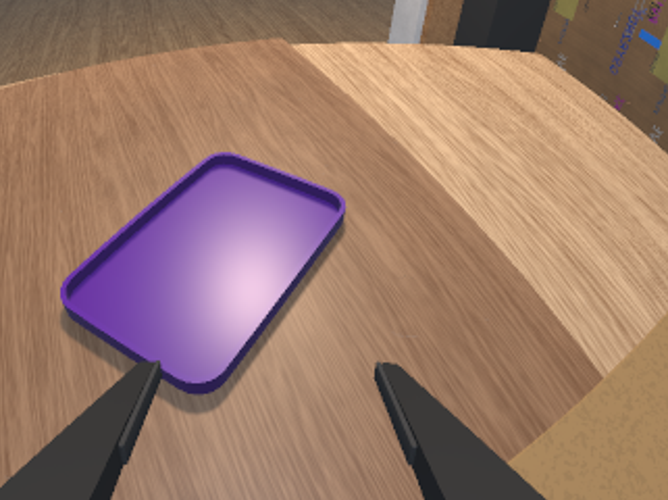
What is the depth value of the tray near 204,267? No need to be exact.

Approximately 0.23 meters.

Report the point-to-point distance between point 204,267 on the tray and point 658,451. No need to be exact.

About 0.22 meters.

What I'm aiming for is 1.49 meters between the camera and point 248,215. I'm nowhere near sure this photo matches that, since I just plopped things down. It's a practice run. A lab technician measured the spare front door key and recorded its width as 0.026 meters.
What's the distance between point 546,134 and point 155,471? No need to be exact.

Somewhere around 0.41 meters.

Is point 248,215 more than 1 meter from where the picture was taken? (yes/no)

no

